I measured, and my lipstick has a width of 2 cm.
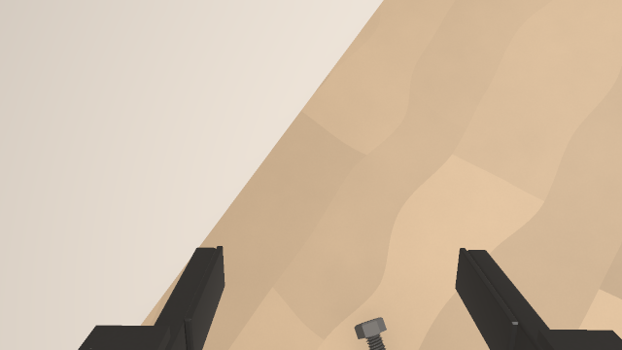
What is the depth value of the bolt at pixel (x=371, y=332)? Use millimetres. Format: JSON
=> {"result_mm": 206}
